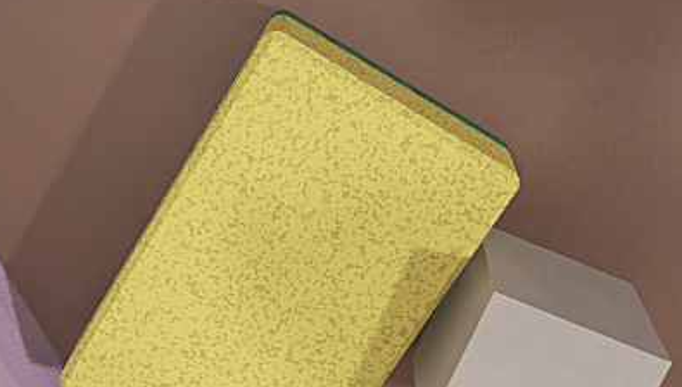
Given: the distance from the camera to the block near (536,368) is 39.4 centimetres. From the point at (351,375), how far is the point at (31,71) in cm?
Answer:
14.3
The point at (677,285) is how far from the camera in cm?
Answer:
45.2
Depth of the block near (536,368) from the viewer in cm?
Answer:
39.4
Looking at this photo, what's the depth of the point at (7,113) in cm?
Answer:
43.8
